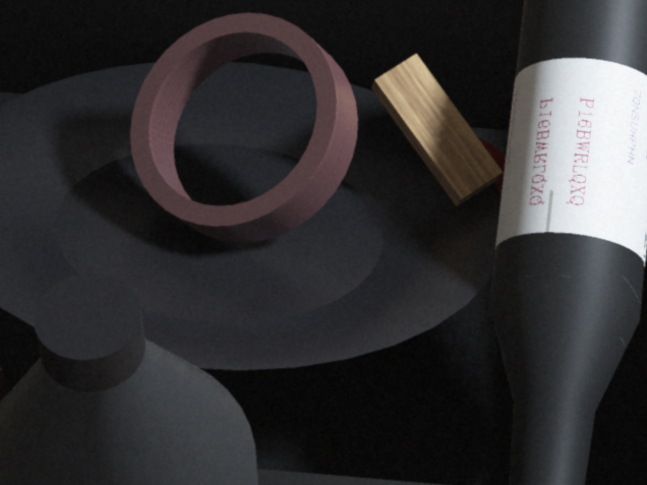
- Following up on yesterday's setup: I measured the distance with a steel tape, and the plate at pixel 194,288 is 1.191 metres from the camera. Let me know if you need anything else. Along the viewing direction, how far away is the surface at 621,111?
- Roughly 1.172 metres.
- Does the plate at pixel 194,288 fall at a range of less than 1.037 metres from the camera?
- No.
